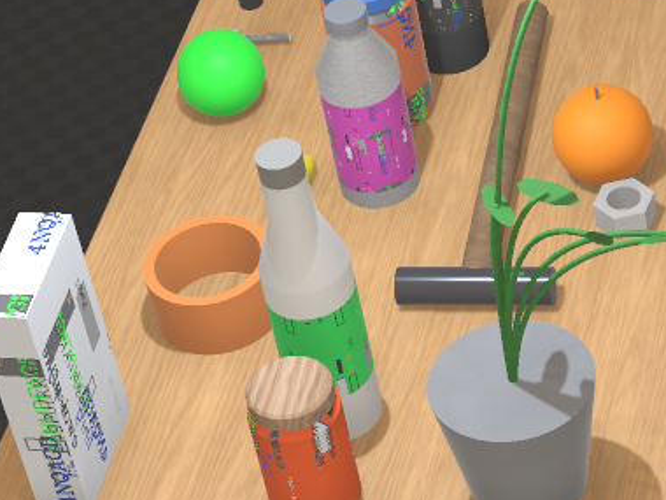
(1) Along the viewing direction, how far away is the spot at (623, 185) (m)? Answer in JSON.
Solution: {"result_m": 2.07}
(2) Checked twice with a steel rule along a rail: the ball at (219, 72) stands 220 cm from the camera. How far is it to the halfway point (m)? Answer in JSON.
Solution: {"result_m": 1.1}
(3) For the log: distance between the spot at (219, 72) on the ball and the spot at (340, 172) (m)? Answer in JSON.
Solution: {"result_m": 0.14}
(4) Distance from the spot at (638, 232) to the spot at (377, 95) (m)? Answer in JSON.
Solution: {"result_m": 0.4}
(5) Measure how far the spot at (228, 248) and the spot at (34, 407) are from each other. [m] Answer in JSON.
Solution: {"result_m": 0.26}
